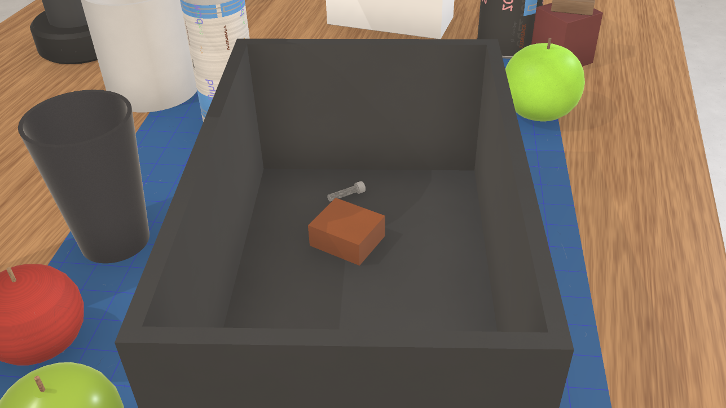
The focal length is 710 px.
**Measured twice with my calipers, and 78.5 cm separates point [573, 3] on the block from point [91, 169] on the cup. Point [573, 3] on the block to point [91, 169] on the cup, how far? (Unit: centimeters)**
78.5 cm

